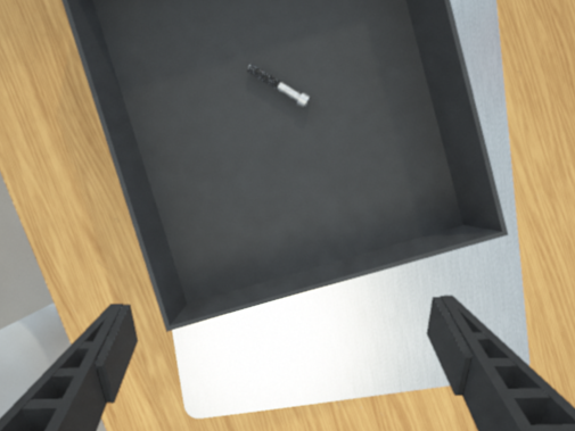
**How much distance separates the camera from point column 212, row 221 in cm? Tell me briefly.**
Point column 212, row 221 is at a depth of 39.6 centimeters.

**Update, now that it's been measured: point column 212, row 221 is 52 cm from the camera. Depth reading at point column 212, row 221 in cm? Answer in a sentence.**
The distance from the camera to point column 212, row 221 is 52 centimeters.

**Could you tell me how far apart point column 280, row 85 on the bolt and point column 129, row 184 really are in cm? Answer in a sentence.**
Measured in 3D, the distance from point column 280, row 85 on the bolt to point column 129, row 184 is 19.2 centimeters.

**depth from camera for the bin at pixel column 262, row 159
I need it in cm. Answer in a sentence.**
Along the camera's viewing axis, the bin at pixel column 262, row 159 is 51.8 centimeters out.

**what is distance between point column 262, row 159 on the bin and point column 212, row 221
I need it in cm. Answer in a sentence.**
The segment joining point column 262, row 159 on the bin and point column 212, row 221 has a length of 9 centimeters.

